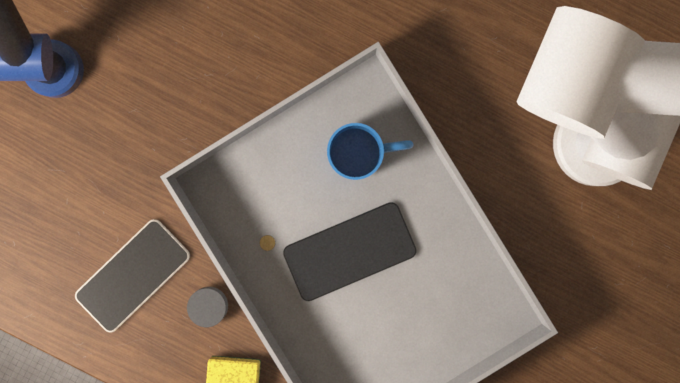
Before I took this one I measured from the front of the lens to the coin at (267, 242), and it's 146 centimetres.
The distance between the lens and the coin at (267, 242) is 146 centimetres.
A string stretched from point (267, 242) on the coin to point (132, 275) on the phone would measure 17 centimetres.
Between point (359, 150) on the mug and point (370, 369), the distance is 27 centimetres.
